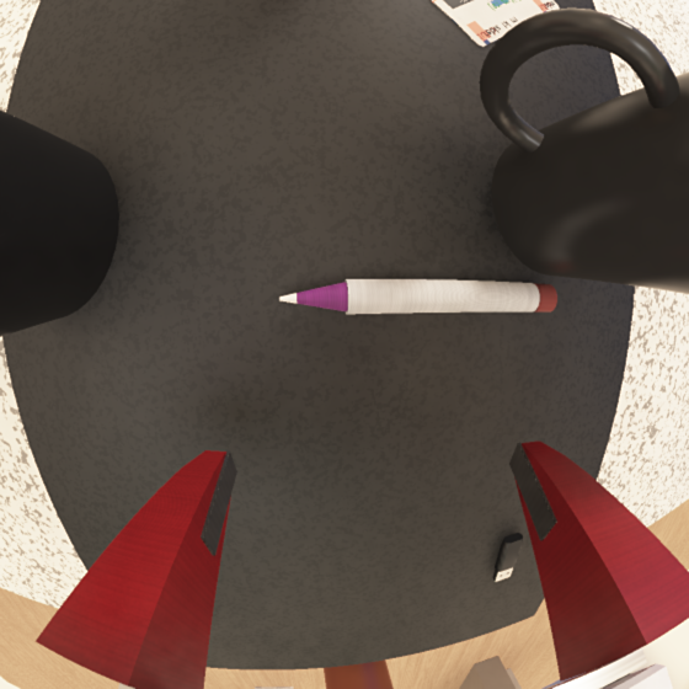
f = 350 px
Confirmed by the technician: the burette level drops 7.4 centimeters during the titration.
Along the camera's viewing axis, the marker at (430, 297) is 12.3 centimeters out.
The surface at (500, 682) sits 136.3 centimeters from the camera.
